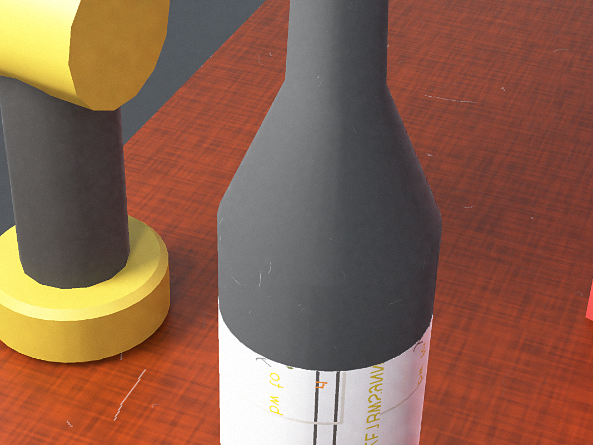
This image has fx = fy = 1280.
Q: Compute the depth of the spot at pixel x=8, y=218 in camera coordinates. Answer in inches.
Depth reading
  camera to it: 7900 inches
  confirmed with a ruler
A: I think there's been a mix-up: it looks like 85.5 inches, not 7900 inches.
